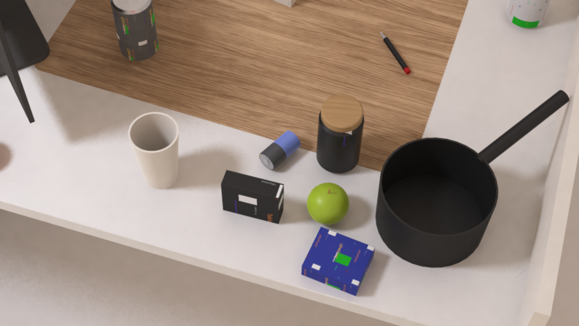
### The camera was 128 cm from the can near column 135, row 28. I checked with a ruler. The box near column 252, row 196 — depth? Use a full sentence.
Relative to the camera, the box near column 252, row 196 sits at a depth of 115 cm.

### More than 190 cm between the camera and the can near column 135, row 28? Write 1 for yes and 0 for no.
0

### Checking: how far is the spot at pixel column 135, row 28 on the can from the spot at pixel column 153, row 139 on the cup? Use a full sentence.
Taking depth into account, the spot at pixel column 135, row 28 on the can and the spot at pixel column 153, row 139 on the cup are 17 cm apart.

